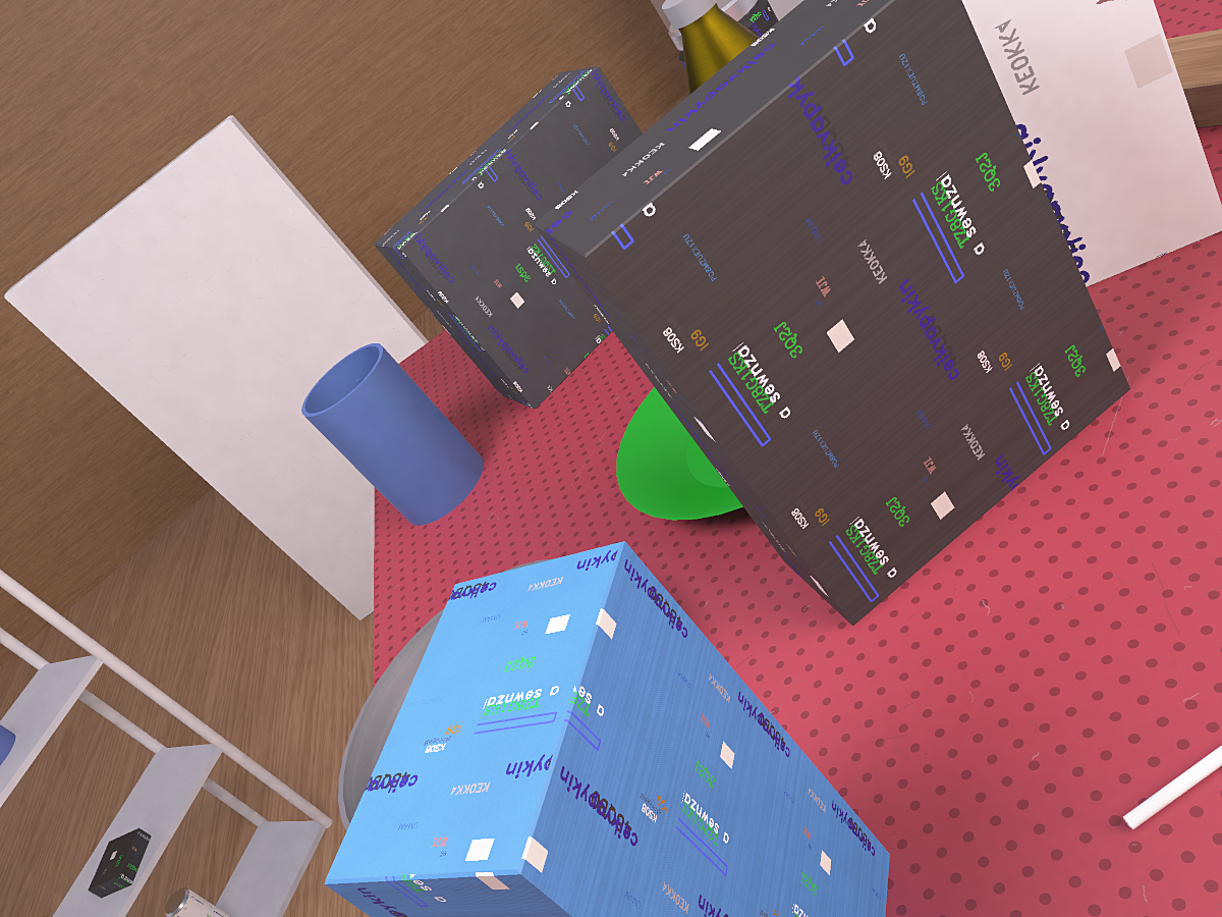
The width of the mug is 6.7 centimeters.
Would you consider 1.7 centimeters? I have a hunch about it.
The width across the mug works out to 6.7 centimeters.
